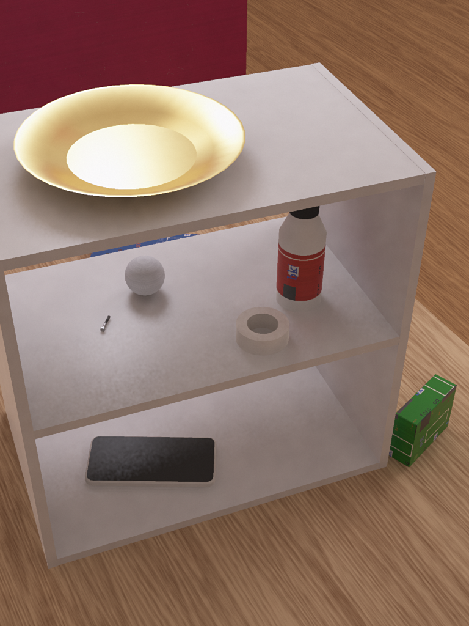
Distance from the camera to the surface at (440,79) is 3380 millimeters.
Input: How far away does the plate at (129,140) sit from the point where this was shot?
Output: The plate at (129,140) sits 860 millimeters from the camera.
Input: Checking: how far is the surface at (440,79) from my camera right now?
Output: In camera coordinates, the surface at (440,79) has a depth of 3380 millimeters.
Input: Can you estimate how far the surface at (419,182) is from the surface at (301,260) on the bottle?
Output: From the surface at (301,260) on the bottle to the surface at (419,182) it is 157 millimeters.
